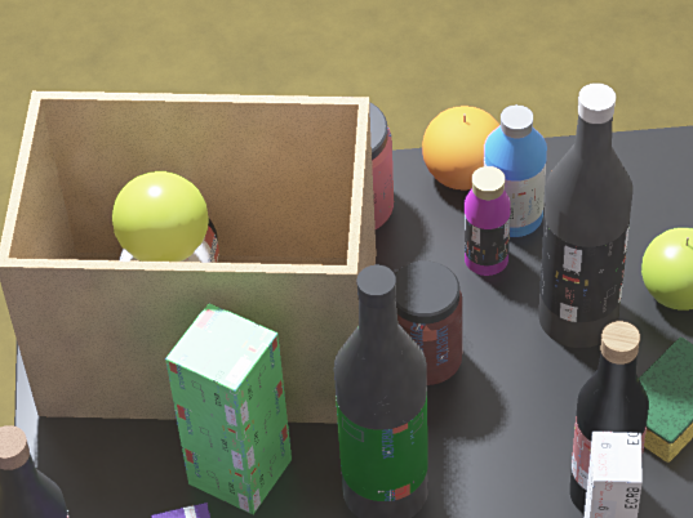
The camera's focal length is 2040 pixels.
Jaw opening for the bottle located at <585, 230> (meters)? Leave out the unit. 0.07
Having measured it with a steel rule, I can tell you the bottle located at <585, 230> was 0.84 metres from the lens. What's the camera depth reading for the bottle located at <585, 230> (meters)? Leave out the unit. 0.84
